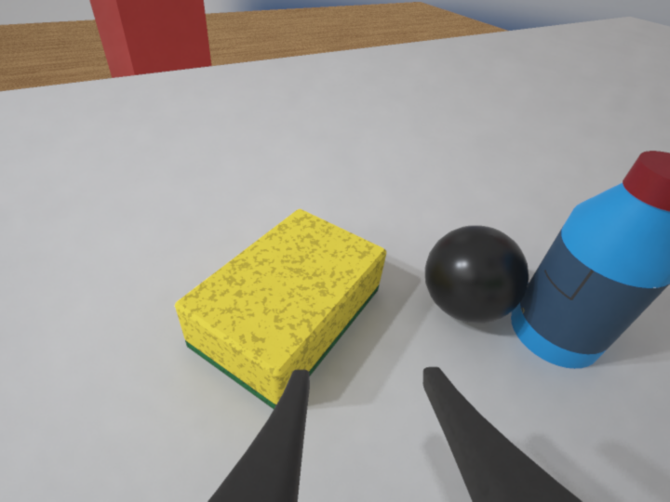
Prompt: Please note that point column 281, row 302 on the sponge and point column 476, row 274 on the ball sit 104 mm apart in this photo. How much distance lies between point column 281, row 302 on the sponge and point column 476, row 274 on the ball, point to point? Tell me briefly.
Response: Straight line: 104 mm.

